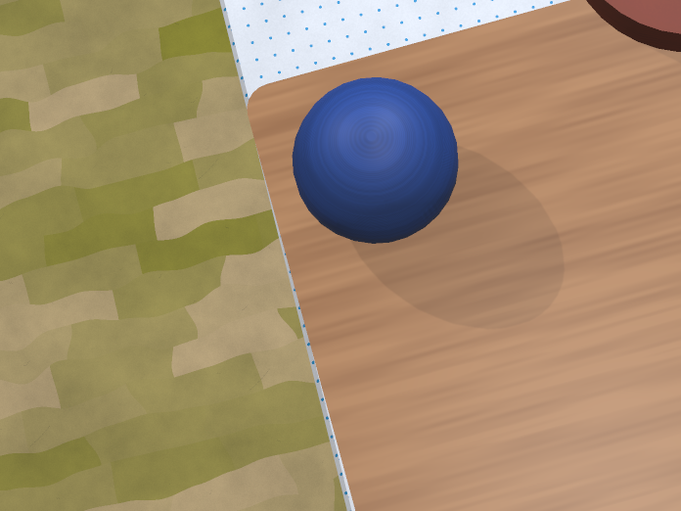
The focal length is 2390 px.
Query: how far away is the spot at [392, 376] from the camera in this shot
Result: 103.1 centimeters.
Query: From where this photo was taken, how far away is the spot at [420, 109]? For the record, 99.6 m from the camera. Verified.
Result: 99.6 m can't be right. It looks like about 99.6 centimeters.
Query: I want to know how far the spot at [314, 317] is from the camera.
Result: 104 centimeters.
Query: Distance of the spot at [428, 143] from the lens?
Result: 99.1 centimeters.
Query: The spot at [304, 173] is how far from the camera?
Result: 100.1 centimeters.
